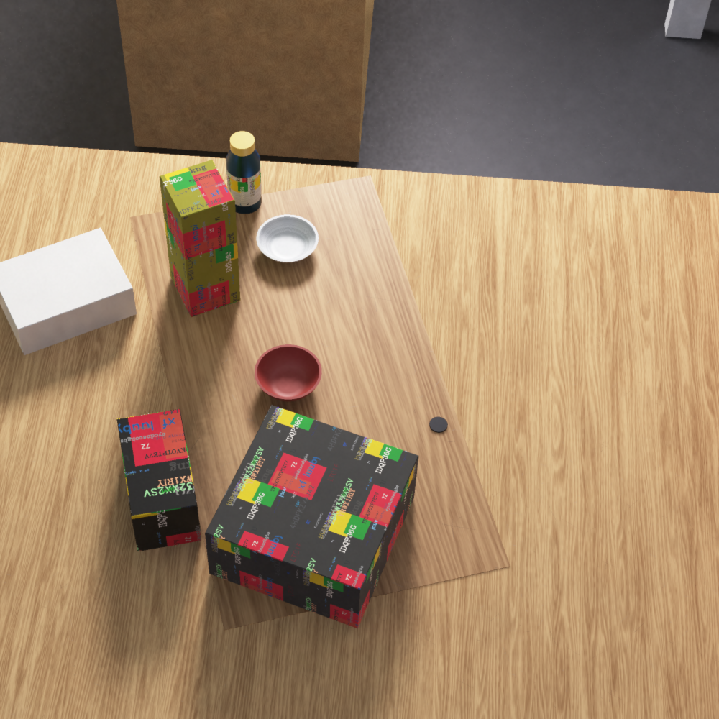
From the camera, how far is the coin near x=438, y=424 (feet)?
5.7 feet
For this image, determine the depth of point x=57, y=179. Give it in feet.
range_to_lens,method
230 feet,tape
I think there's been a mix-up: it looks like 6.4 feet, not 230 feet.
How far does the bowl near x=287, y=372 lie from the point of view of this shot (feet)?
5.8 feet
